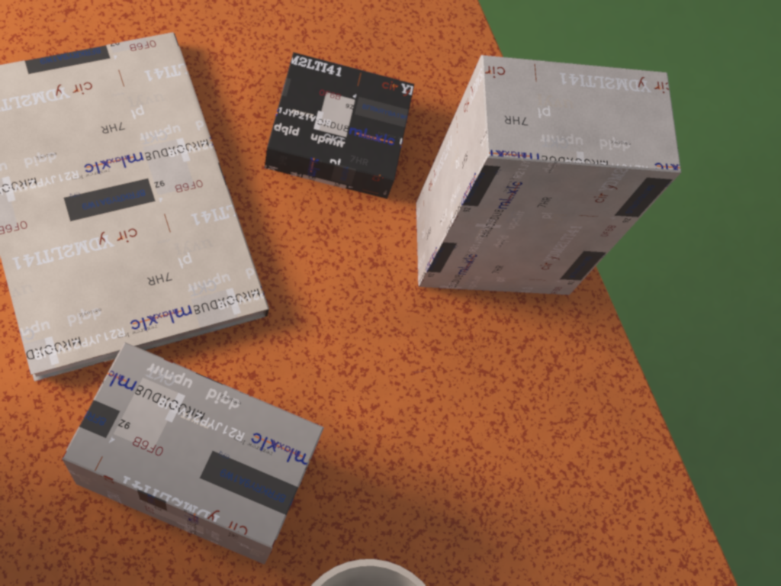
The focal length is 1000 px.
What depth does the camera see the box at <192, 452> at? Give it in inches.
20.5 inches

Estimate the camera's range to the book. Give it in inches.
24.5 inches

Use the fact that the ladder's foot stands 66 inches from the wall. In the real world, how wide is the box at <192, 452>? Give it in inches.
4.6 inches

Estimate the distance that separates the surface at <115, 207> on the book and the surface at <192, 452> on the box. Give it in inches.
7.2 inches

